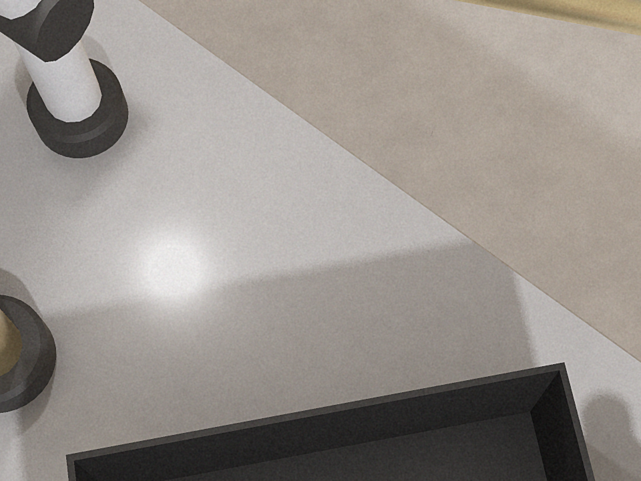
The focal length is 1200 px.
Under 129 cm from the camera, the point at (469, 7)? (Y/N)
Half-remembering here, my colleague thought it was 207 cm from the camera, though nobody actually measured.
N
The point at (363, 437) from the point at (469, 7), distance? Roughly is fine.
~102 cm
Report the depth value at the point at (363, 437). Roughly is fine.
~80 cm
